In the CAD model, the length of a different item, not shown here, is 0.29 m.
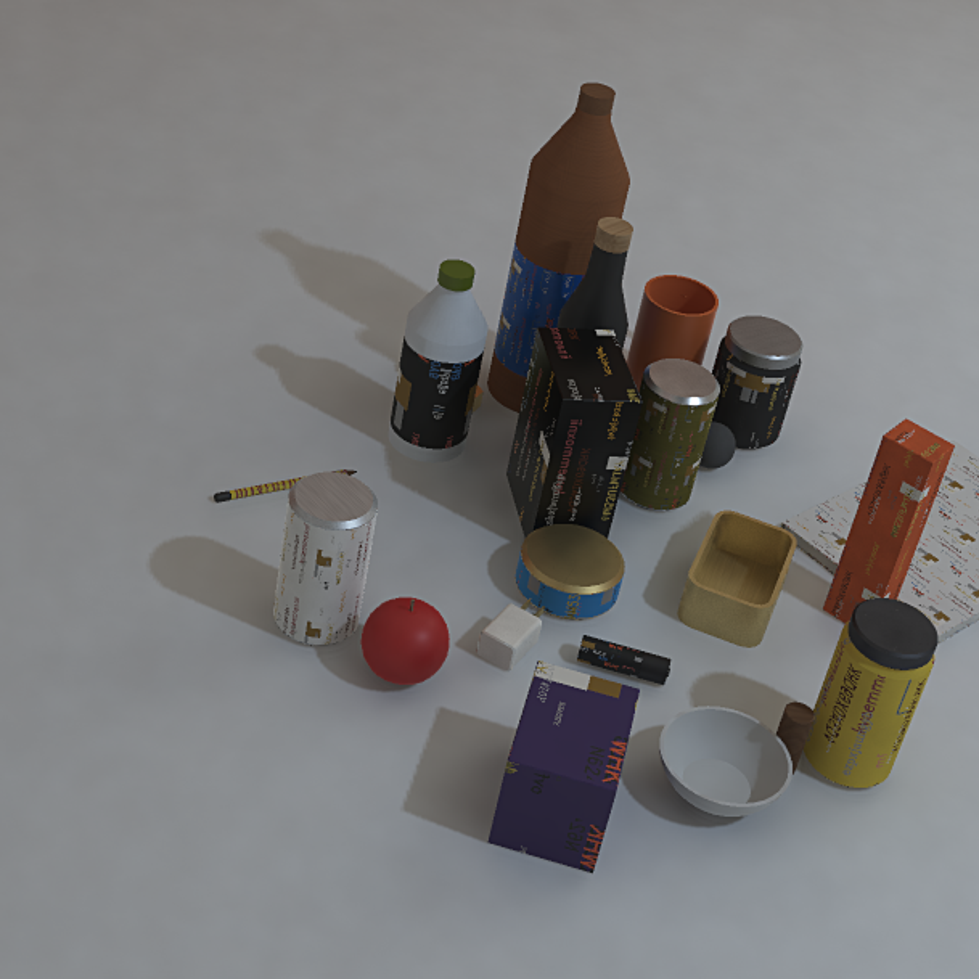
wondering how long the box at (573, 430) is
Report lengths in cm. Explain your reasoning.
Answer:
Distance ≈ 153.5 cm
Edge pixels: (556, 523), (597, 329)
Span in the image = √((597 - 556)² + (523 - 329)²) = 198 px
Focal length ≈ 1870 px
Actual span = distance × span in the image / focal length = 153.5 × 198 / 1870 = 16.3 cm
